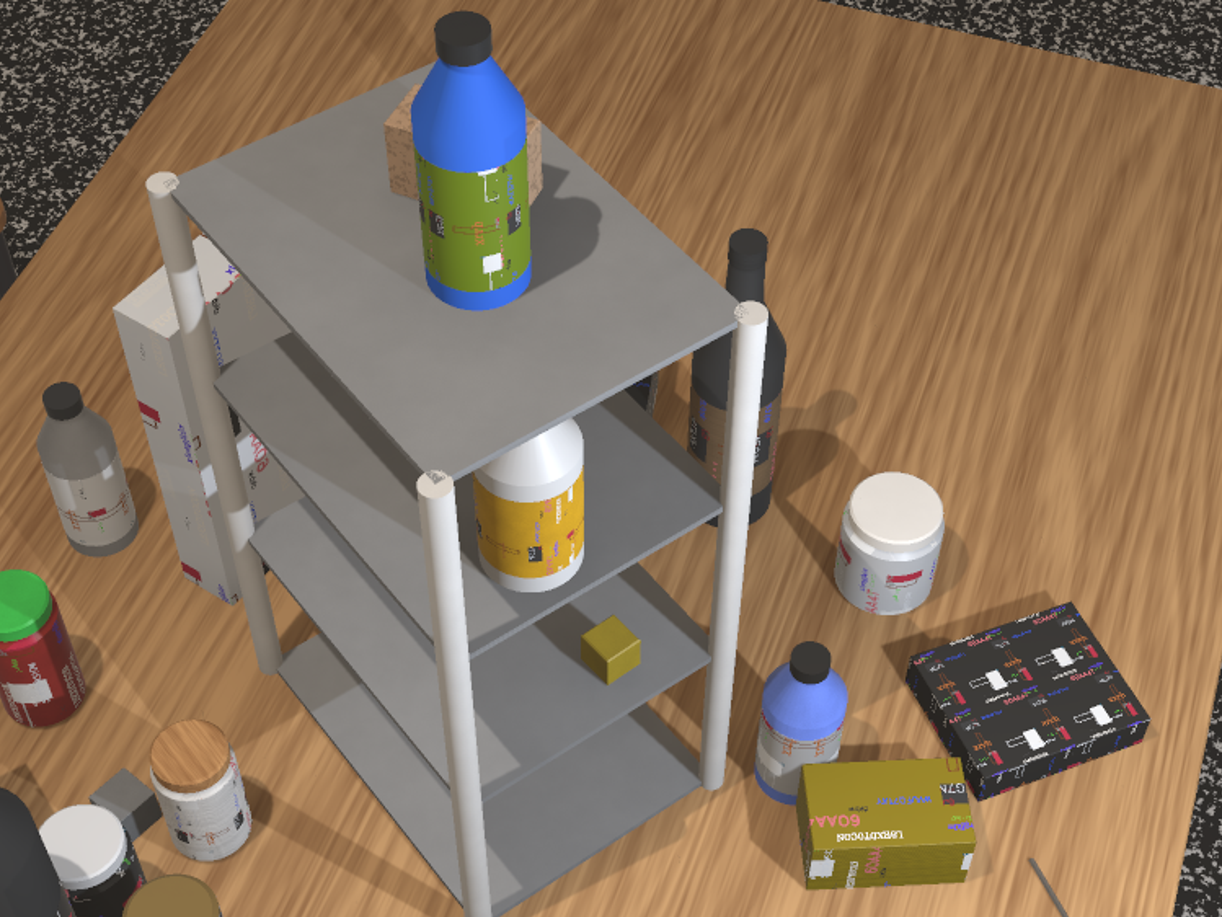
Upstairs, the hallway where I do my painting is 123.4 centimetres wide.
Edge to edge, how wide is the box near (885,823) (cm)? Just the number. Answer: 12.9
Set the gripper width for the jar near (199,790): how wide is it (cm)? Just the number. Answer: 5.9
